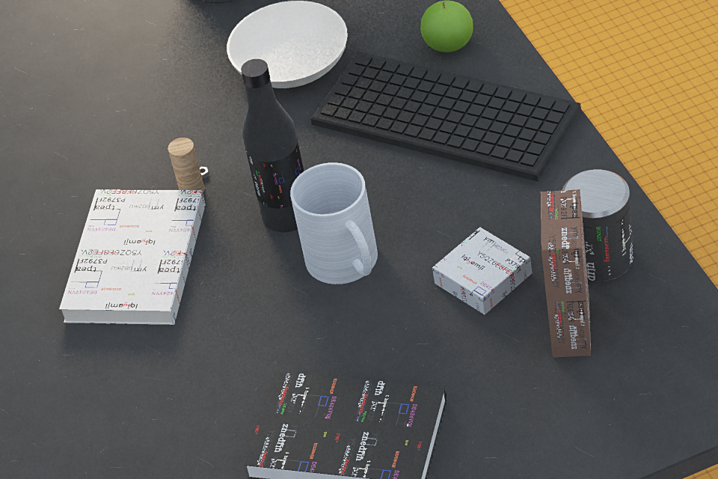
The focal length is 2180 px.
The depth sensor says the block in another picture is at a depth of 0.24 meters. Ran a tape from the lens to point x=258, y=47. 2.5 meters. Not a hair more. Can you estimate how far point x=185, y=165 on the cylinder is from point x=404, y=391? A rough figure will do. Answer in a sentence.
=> The straight-line distance between point x=185, y=165 on the cylinder and point x=404, y=391 is 0.4 meters.
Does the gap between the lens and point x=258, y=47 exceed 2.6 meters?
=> No
